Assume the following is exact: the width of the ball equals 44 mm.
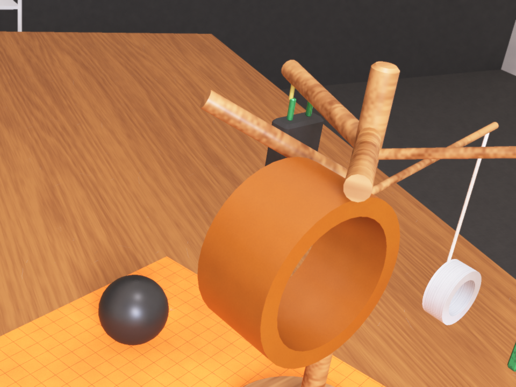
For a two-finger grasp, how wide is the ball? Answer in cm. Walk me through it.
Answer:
Physical span = 4.4 cm (your figure)
There's nothing to calculate: the width is 4.4 cm.
